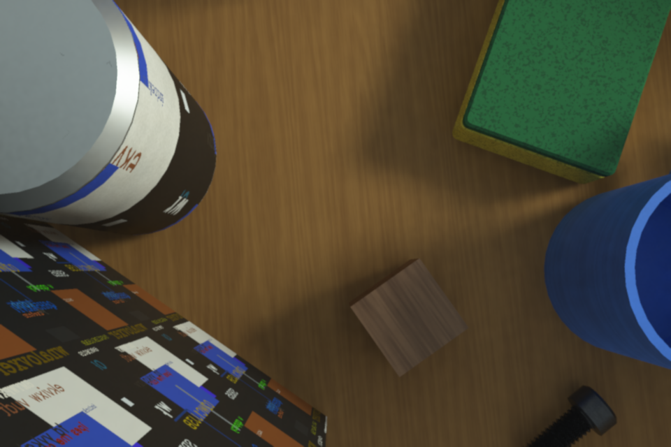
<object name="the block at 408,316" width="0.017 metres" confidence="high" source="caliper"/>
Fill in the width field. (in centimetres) 1.7 centimetres
